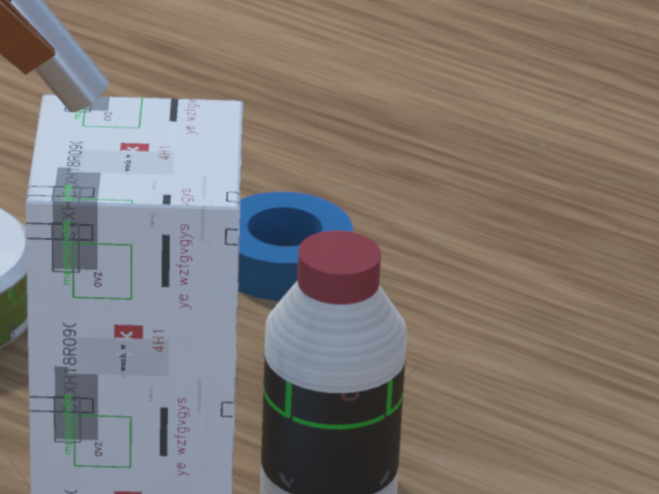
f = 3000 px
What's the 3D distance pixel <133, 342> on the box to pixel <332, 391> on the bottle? Around 121 millimeters.
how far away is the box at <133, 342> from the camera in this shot About 988 millimeters.
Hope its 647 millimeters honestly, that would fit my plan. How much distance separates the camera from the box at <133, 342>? About 988 millimeters from the camera.
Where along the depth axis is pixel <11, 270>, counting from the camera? 1205 millimeters from the camera.
